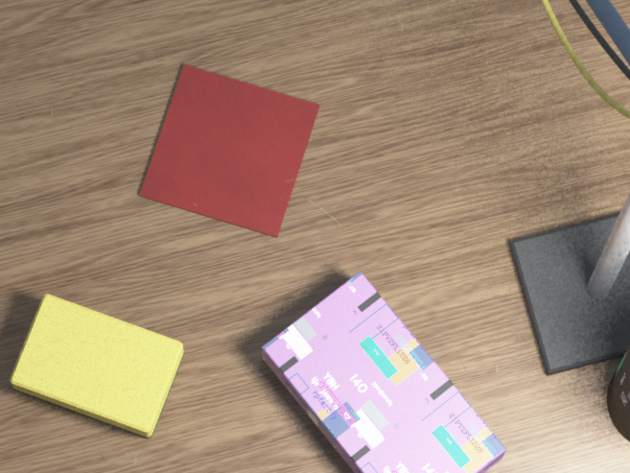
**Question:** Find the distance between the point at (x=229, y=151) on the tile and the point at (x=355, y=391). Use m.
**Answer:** approx. 0.22 m

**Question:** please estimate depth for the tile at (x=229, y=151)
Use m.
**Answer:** approx. 2.08 m

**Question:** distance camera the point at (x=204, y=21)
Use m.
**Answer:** approx. 2.11 m

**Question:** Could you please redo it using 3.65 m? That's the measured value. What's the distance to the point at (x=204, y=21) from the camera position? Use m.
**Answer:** 3.65 m

